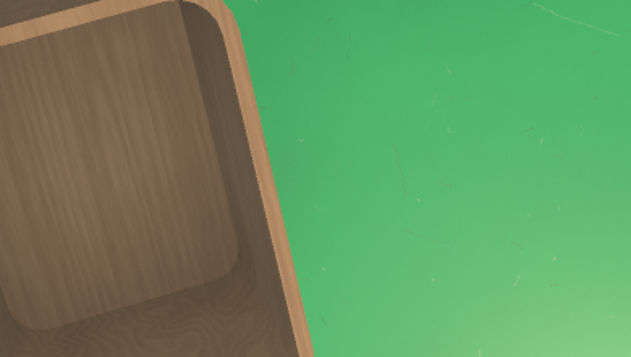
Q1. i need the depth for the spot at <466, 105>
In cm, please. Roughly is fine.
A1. 29 centimetres

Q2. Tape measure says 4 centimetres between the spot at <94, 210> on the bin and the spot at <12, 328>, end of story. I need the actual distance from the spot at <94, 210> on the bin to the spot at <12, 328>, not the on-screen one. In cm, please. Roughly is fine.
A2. 4 centimetres

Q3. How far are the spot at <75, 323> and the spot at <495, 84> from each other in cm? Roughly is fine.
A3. 14 centimetres

